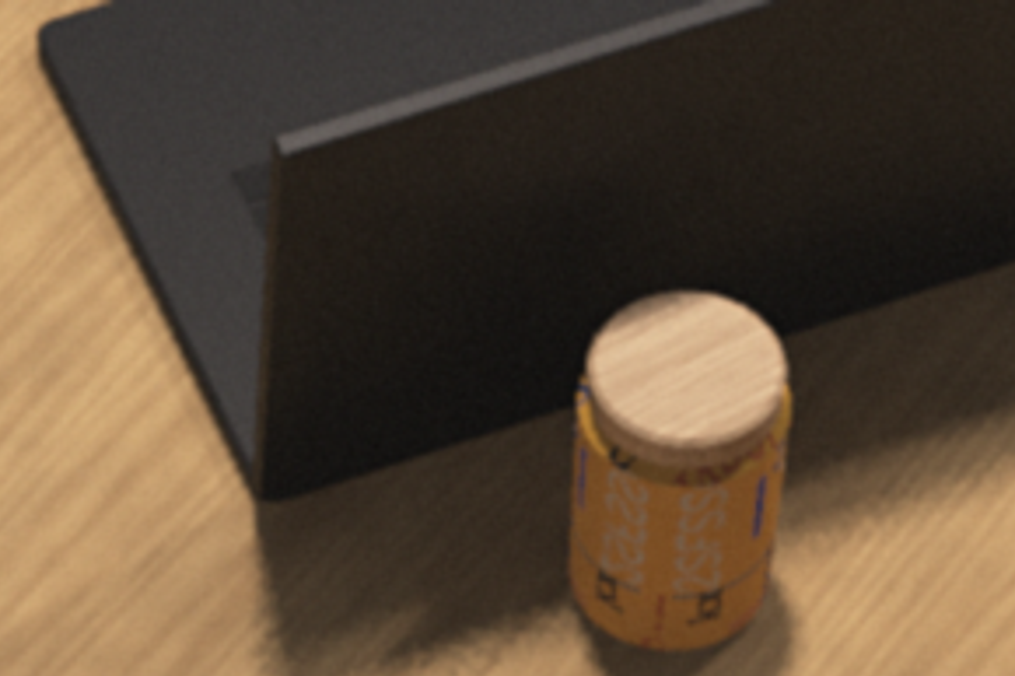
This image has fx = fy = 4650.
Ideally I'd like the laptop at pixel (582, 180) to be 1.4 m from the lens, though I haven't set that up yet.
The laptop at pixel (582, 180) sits 1.5 m from the camera.
